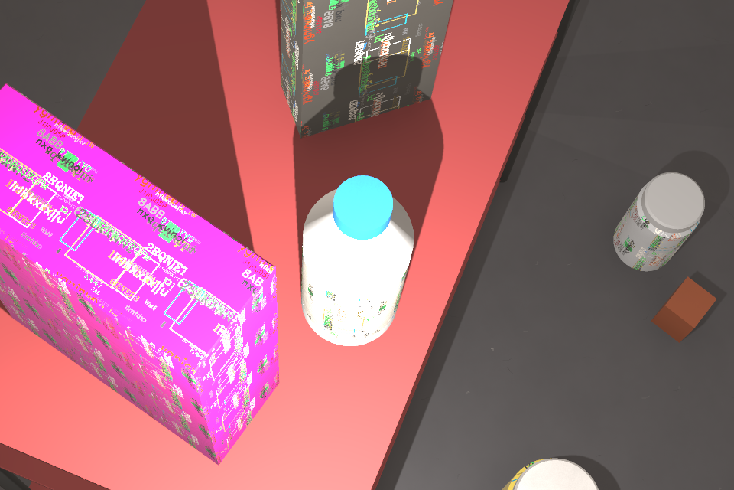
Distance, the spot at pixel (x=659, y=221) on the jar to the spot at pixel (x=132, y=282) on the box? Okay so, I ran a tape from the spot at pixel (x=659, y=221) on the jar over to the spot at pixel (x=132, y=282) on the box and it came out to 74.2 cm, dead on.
74.2 cm.
